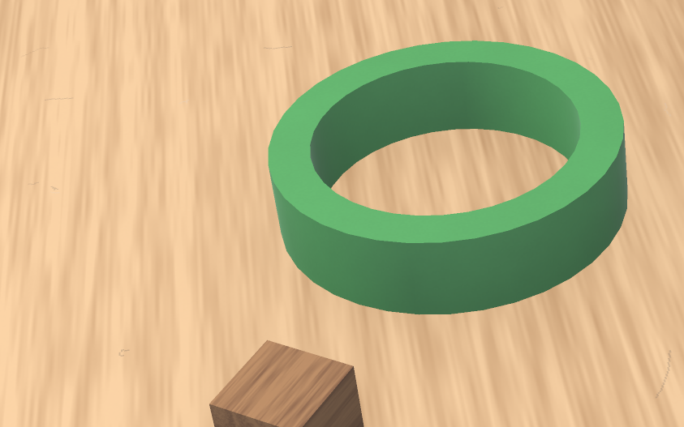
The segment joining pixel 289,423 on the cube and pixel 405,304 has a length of 2.9in.
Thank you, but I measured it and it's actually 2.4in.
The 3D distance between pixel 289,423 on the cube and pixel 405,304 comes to 2.4in.
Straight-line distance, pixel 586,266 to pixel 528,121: 2.1in.
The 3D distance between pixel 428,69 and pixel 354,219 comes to 2.5in.
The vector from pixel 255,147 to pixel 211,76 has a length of 1.5in.
